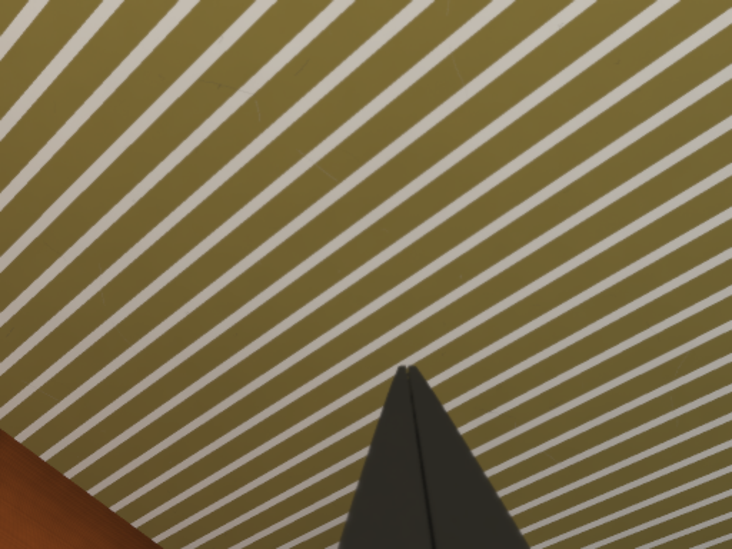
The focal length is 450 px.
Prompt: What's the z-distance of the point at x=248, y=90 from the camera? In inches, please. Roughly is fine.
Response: 6 inches or so.

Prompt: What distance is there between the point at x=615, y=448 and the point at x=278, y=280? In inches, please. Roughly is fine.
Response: It's about 7 inches.

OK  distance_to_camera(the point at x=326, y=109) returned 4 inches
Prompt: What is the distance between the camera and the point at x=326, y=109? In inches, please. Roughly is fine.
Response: You said it's 4 inches.

